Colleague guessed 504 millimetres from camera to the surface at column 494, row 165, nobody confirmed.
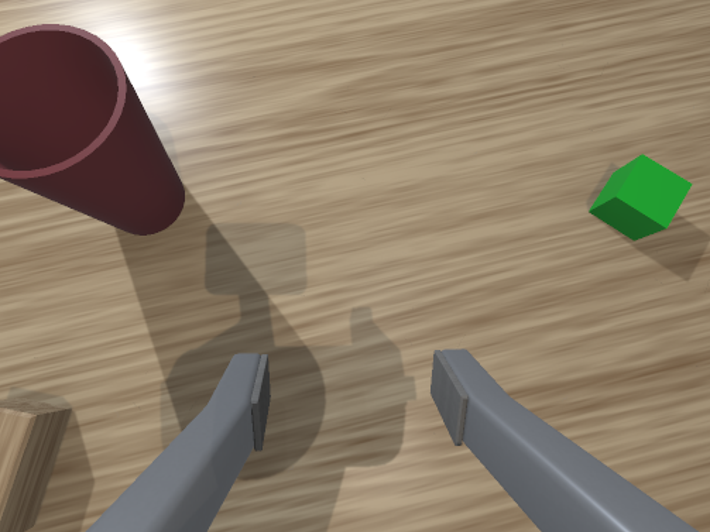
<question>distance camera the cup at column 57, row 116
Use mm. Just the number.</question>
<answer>172</answer>
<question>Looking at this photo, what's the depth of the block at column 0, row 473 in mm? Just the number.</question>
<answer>158</answer>
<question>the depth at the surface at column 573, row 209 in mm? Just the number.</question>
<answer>249</answer>
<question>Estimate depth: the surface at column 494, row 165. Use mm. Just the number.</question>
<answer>251</answer>
